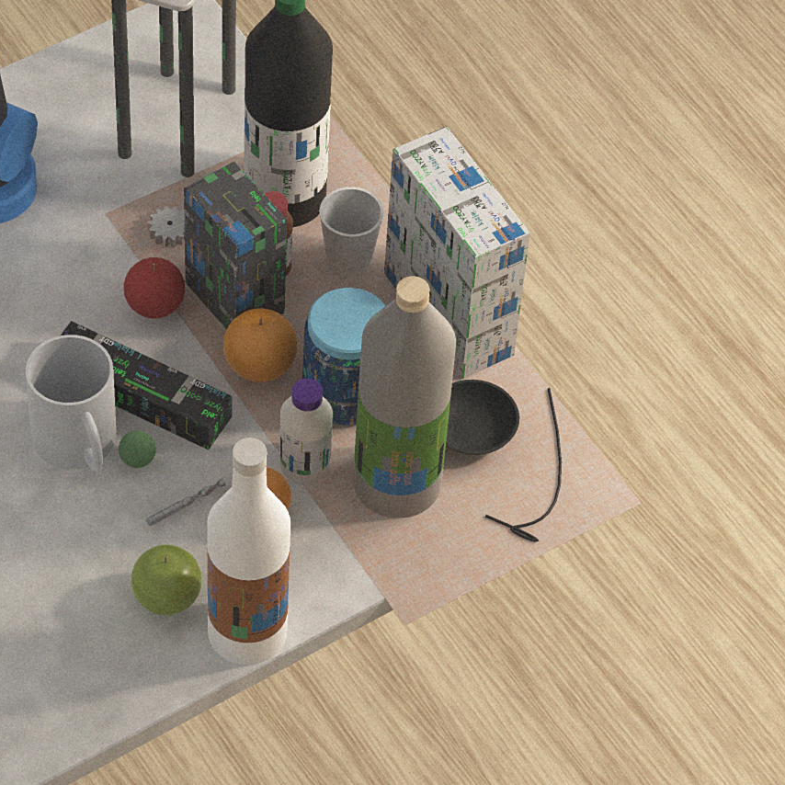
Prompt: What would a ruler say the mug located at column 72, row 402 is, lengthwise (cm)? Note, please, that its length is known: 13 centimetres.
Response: It's 13 cm, as stated.

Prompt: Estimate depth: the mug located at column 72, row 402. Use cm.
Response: 295 cm.

